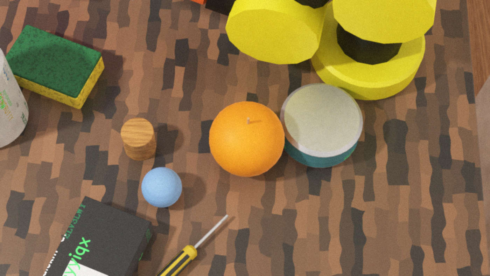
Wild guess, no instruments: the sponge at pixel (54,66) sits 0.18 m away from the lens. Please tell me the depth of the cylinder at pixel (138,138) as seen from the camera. 0.765 m
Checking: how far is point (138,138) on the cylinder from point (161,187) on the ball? 0.059 m
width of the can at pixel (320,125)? 0.082 m
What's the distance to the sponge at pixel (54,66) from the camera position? 0.803 m
